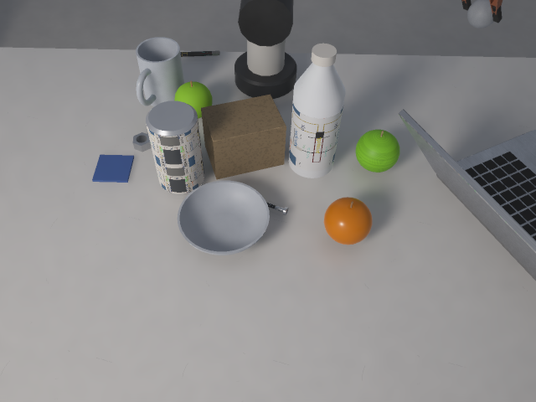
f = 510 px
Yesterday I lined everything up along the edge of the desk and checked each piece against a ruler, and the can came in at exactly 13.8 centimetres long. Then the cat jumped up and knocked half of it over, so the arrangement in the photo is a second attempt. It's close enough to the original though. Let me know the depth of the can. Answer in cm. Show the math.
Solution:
Real span = 13.8 cm (as stated)
Endpoints: (169, 101), (181, 194)
Span in the image = √((181 − 169)² + (194 − 101)²) = 94 px
Depth = focal length × real span / span in the image = 510 × 13.8 / 94 = 74.9 cm
